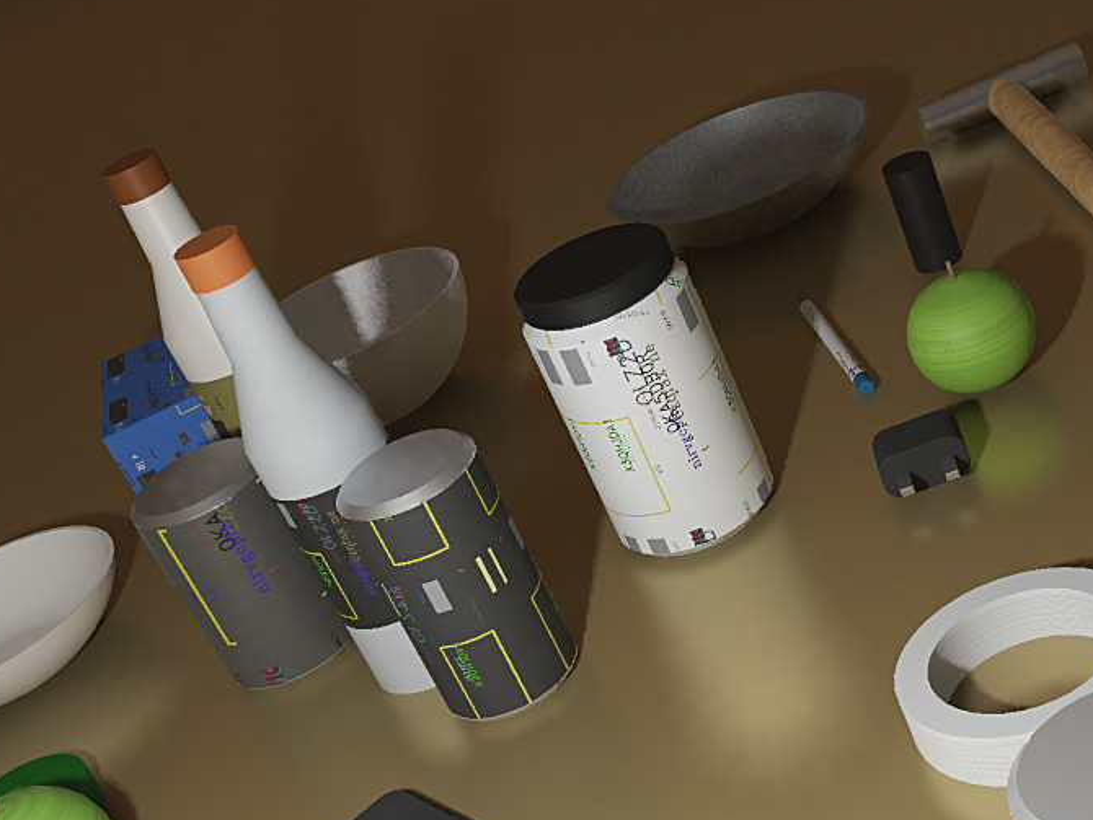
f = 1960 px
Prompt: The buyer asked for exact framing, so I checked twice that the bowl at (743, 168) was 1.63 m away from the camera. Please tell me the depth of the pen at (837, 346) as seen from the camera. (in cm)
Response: 130.1

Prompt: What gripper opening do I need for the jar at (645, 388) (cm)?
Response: 9.7

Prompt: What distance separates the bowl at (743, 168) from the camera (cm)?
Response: 163

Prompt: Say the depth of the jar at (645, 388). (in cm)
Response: 110.2

